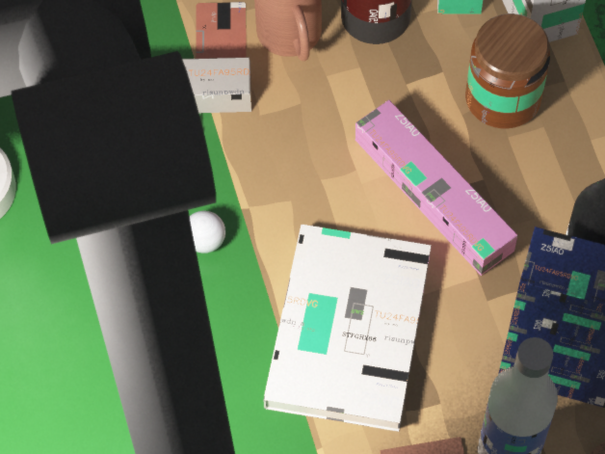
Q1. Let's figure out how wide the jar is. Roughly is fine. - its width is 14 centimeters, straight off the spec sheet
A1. 14 centimeters.

